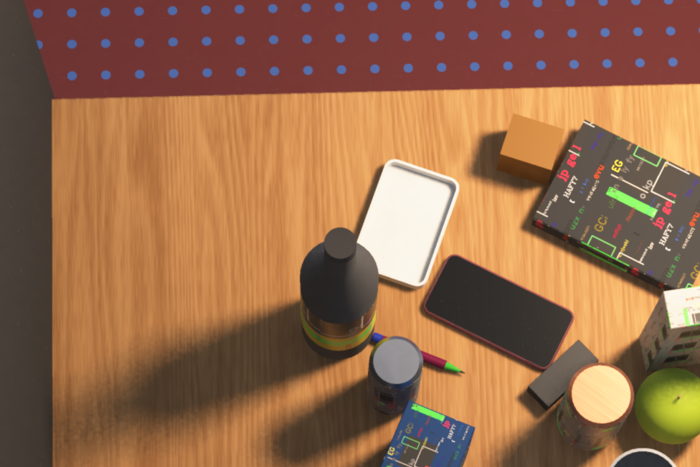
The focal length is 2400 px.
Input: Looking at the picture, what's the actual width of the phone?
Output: 7 centimetres
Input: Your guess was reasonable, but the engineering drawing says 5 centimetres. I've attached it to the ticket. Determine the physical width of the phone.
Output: 5 centimetres
